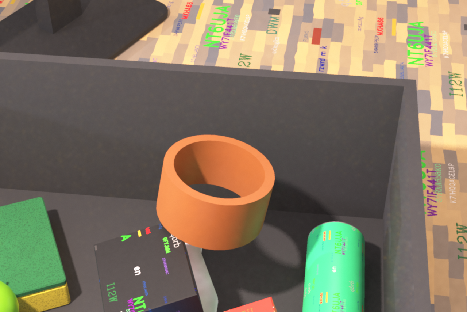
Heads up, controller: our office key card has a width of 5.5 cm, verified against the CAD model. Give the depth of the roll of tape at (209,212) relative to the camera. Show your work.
Actual span ≈ 8.9 cm
Edges: (160, 179), (268, 205)
Apparent span = √((268 − 160)² + (205 − 179)²) = 111 px
Focal length ≈ 860 px
Depth = focal length × actual span ÷ apparent span = 860 × 8.9 ÷ 111 = 69.0 cm
